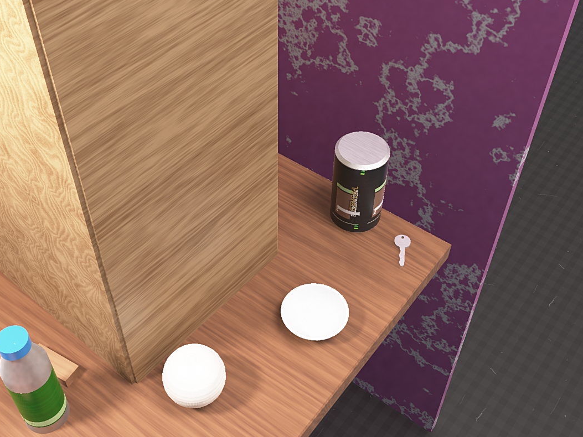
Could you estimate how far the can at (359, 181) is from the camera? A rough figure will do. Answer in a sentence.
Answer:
The scene depth at the can at (359, 181) is 0.91 m.
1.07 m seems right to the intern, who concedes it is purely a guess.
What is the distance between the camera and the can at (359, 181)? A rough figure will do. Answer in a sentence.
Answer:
The z-distance from the camera to the can at (359, 181) is 0.91 m.
